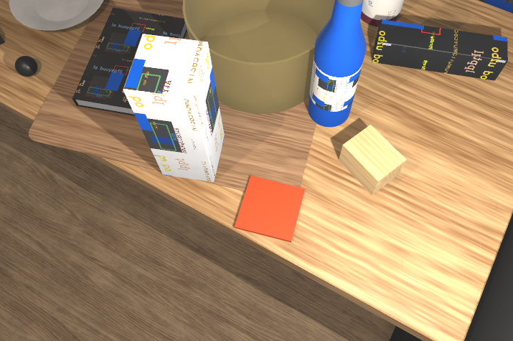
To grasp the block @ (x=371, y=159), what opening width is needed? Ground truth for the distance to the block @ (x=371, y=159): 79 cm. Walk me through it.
Distance from the camera: about 79.0 cm, as given
Opposite edges: (352, 138), (391, 180)
Apparent span = sqrt((391 - 352)^2 + (180 - 138)^2) = 57 px
Focal length: about 500 px
Actual span = distance from the camera * apparent span / focal length = 79.0 * 57 / 500 = 9.0 cm
